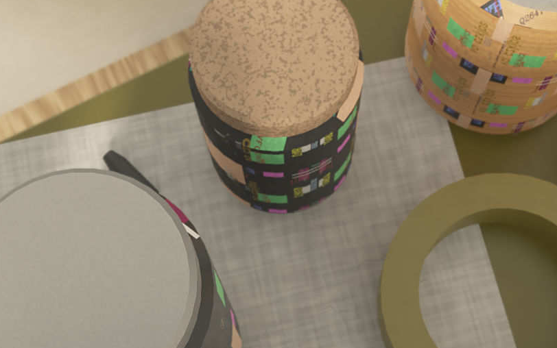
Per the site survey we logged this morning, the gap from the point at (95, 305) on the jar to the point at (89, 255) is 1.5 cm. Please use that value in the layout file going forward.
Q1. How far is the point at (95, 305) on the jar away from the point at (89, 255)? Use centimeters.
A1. 1.5 cm.

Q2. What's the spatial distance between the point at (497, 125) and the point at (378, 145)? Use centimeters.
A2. 5.7 cm.

